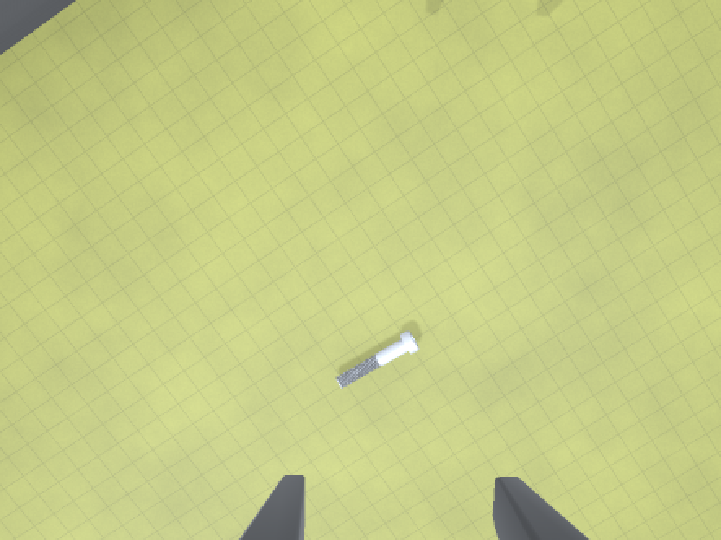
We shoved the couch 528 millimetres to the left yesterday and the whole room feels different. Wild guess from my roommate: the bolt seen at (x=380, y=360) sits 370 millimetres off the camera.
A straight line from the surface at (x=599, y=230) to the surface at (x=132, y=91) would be 200 millimetres long.
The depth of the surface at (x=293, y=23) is 292 millimetres.
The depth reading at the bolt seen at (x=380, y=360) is 313 millimetres.
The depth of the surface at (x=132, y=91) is 295 millimetres.
